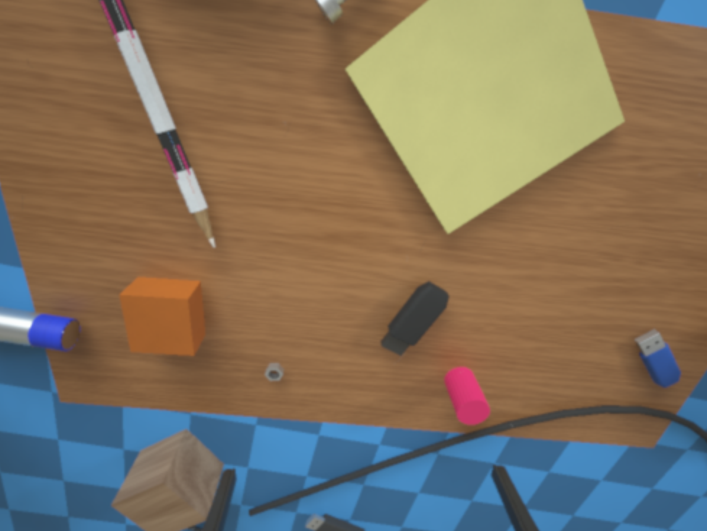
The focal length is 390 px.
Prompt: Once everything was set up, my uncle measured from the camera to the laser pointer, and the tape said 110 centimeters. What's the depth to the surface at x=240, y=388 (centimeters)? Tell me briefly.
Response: Approximately 24 centimeters.

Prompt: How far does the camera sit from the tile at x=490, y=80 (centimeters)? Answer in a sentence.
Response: It's roughly 17 centimeters from the lens.

